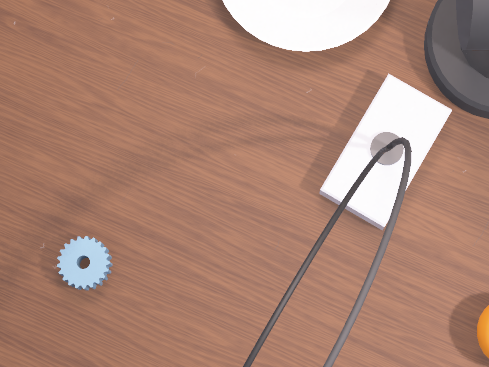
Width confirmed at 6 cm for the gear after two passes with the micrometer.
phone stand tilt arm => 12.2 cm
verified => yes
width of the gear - 6 cm
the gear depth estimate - 152.4 cm
